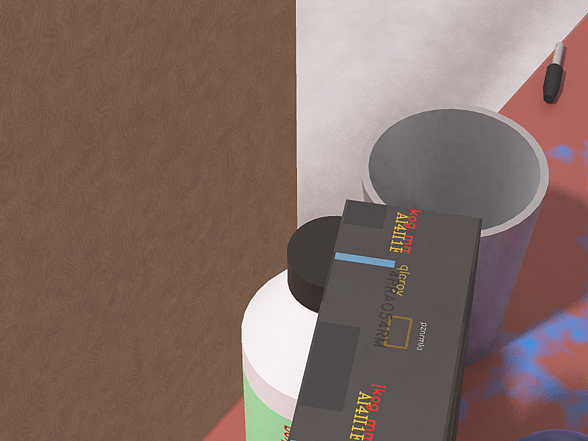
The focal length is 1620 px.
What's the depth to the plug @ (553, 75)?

736 millimetres

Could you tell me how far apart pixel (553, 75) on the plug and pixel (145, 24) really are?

352 millimetres

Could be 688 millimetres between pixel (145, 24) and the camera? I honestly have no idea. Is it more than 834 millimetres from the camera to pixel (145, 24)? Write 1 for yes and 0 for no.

1

